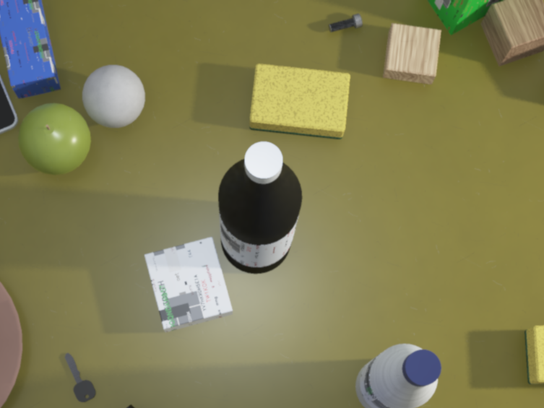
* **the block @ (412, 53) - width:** 5.6 cm.
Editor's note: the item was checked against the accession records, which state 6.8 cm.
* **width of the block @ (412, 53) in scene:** 6.8 cm.
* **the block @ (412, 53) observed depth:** 138.2 cm.
